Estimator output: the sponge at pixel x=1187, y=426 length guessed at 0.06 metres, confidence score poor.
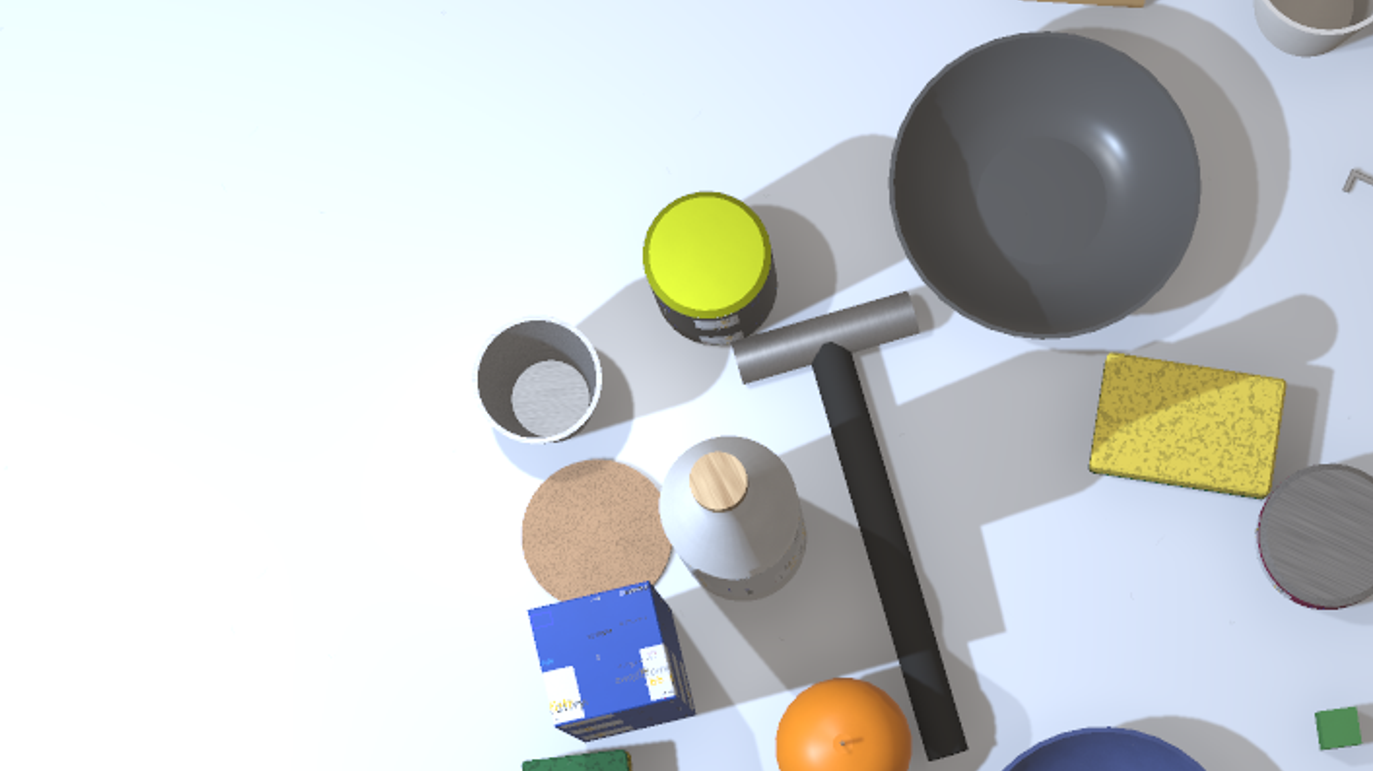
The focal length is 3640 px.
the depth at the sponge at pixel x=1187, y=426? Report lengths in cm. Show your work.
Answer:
Real span ≈ 10.7 cm
Endpoints: (1098, 412), (1277, 440)
Span in the image = √((1277 - 1098)² + (440 - 412)²) = 181 px
Distance from the camera = focal length · real span / span in the image = 3640 · 10.7 / 181 = 215.2 cm
